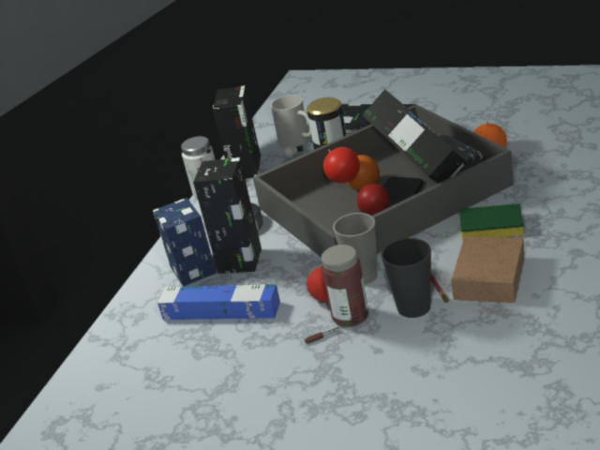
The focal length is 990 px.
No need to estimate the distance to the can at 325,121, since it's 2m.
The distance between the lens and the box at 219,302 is 1.63m.
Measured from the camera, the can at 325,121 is 2m away.
